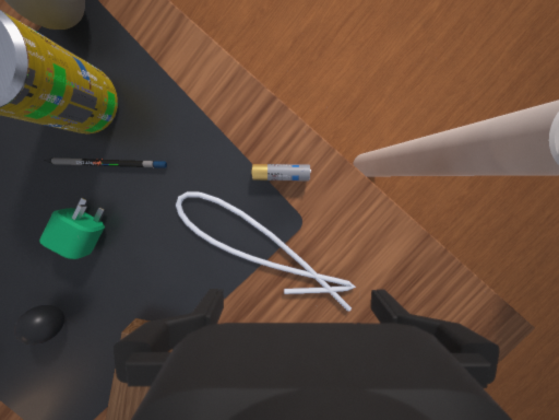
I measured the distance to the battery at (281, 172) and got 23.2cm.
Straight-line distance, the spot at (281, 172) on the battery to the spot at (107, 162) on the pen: 16.7cm.
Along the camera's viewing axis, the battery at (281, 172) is 23.2cm out.
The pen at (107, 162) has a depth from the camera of 23.8cm.
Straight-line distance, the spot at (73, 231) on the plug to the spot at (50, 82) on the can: 12.2cm.
